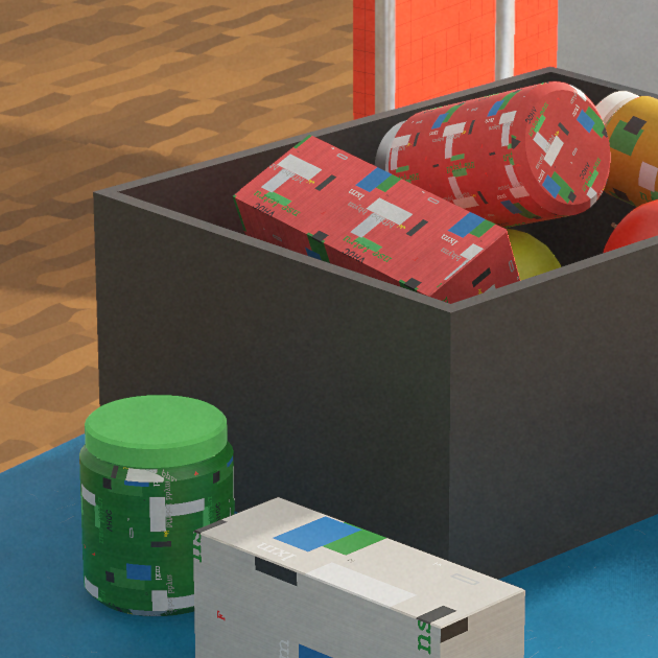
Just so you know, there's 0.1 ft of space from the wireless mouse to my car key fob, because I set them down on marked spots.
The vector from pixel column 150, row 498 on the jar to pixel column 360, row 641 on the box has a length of 0.7 ft.
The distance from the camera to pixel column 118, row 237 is 6.8 ft.
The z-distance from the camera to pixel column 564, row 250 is 7.7 ft.
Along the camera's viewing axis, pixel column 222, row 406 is 6.7 ft out.
